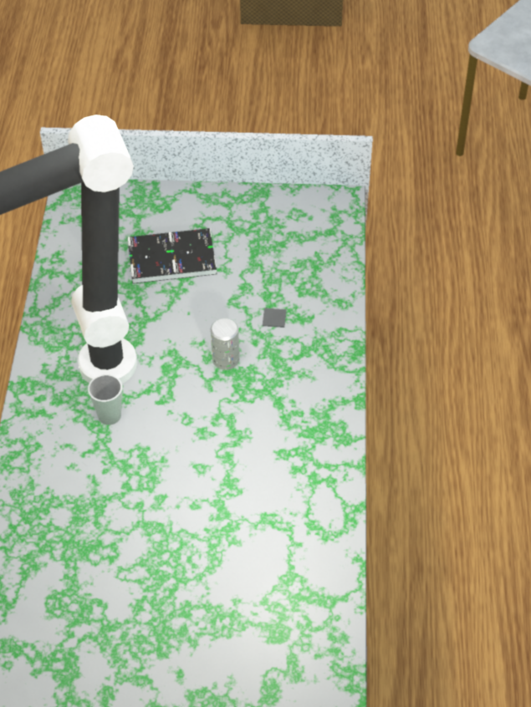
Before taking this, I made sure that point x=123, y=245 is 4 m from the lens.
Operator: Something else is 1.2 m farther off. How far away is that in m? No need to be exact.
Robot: 5.2 m
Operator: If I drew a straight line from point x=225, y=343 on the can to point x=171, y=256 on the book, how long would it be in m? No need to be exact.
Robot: 0.5 m
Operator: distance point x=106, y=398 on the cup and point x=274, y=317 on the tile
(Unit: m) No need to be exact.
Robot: 0.6 m
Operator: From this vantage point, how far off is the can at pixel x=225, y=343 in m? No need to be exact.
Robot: 3.6 m
